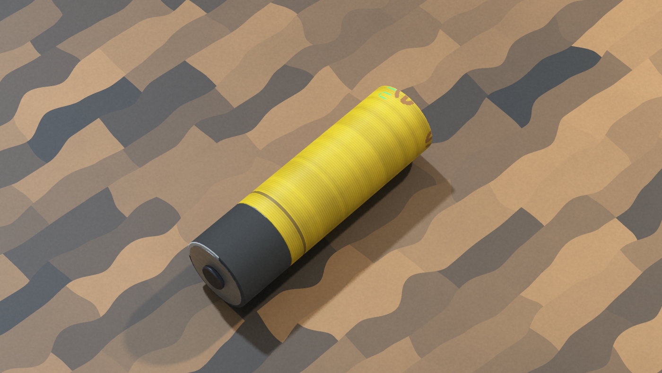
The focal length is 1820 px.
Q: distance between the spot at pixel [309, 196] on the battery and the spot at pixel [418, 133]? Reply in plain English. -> About 3.7 centimetres apart.
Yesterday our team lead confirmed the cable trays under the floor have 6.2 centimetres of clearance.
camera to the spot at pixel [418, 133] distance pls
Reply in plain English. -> The spot at pixel [418, 133] sits about 48 centimetres away.
